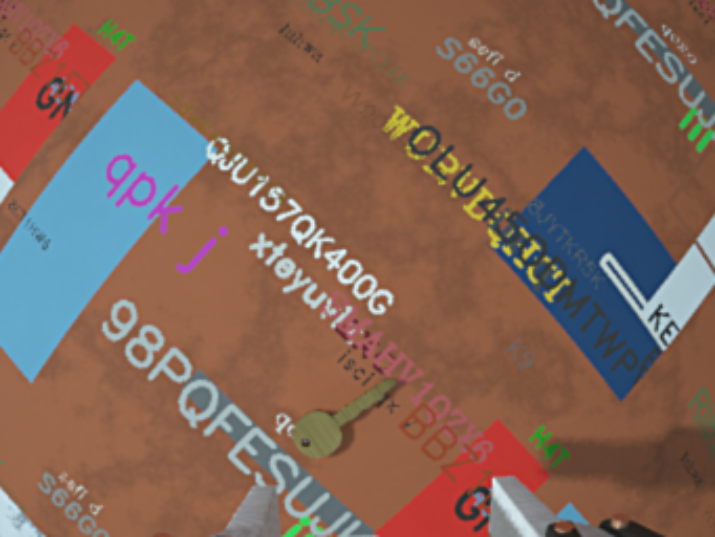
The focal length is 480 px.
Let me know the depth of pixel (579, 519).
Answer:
7.8 in
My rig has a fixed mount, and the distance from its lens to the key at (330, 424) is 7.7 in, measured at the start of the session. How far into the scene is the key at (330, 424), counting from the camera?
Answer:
7.7 in
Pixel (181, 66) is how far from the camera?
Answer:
8.1 in
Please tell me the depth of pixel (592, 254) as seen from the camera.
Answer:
8.1 in
